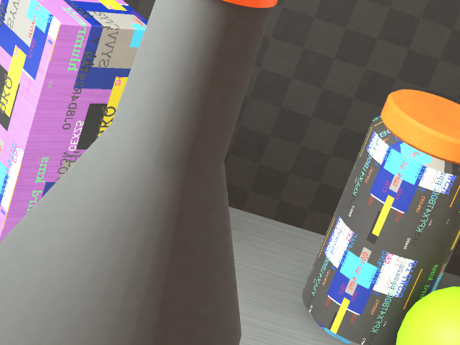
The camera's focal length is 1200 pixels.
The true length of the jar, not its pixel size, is 16.1 cm.
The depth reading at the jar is 70.1 cm.
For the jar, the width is 7.5 cm.
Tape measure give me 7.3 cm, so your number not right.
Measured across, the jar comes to 7.3 cm.
